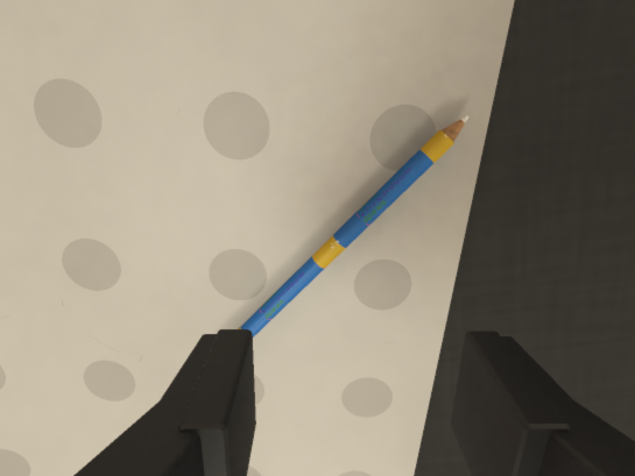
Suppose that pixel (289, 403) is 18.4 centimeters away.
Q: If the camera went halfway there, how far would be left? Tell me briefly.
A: That would be 9.2 centimeters.
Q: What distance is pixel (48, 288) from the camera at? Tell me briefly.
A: Depth: 16.4 centimeters.
